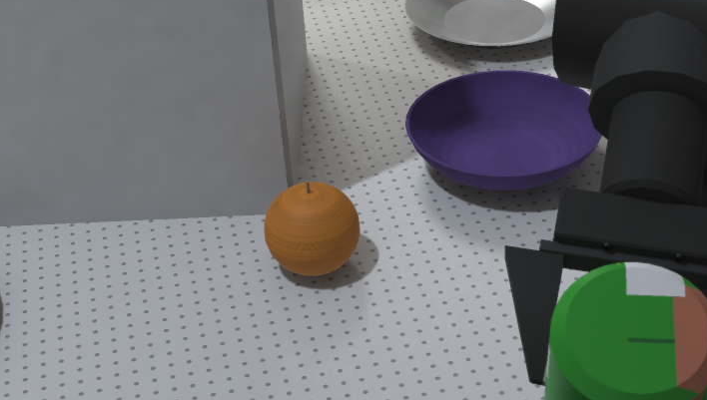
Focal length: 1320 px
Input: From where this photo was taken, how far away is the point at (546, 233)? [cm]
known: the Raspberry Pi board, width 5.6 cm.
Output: 103.6 cm
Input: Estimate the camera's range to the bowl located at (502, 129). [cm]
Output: 115.5 cm
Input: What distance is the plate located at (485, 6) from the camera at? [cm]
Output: 134.5 cm
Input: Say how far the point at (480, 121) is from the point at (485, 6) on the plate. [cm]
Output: 22.7 cm
